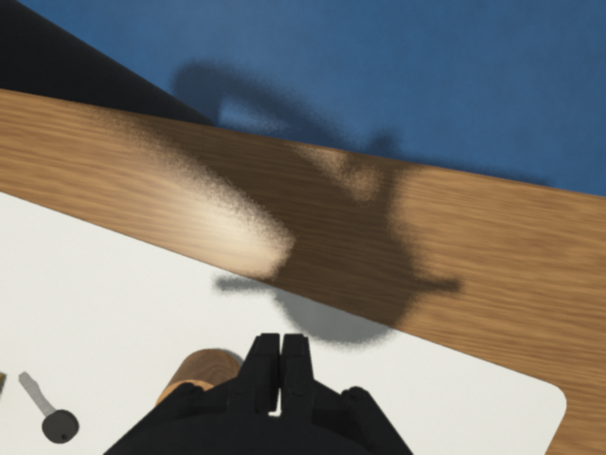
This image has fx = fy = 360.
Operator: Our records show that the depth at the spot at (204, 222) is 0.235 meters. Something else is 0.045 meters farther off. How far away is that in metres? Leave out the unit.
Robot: 0.28
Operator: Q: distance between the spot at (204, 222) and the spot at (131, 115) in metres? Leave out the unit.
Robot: 0.08
